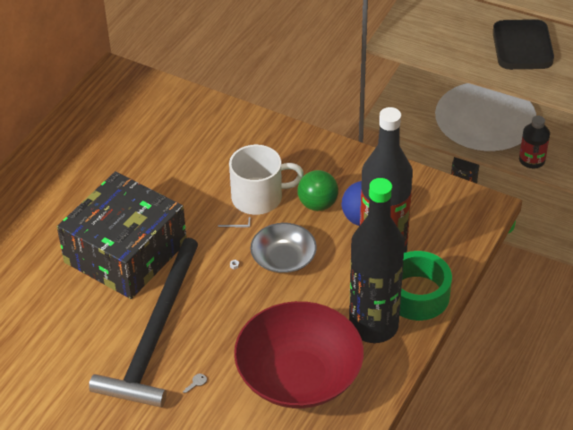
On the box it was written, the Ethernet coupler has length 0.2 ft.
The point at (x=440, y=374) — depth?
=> Around 10.4 ft.
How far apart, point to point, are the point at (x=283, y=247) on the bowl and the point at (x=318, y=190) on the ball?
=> Around 0.4 ft.
